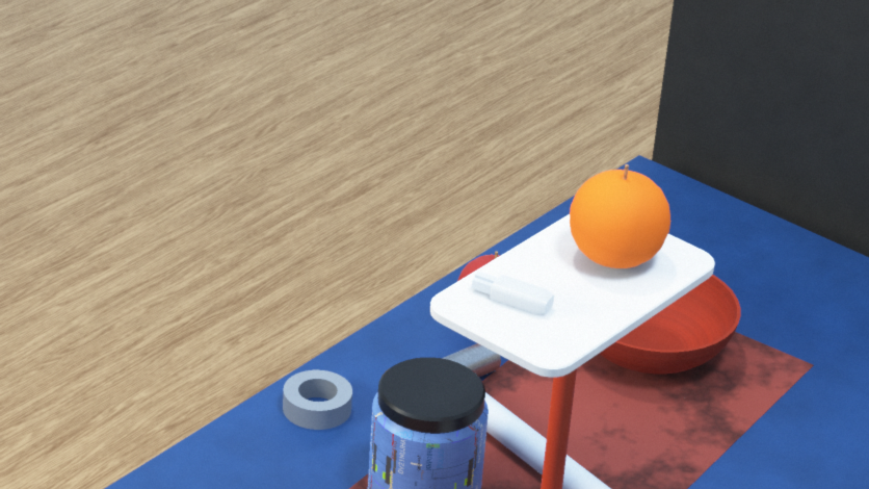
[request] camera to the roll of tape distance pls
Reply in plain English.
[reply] The depth is 1.83 meters.
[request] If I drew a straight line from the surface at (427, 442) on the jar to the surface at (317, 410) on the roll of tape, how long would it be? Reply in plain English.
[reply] Estimated: 0.17 meters.
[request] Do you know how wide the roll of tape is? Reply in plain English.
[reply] That'd be about 0.06 meters.
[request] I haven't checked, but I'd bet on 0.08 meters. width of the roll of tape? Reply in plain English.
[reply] I'd say 0.06 meters.
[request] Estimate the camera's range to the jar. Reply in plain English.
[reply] 1.69 meters.
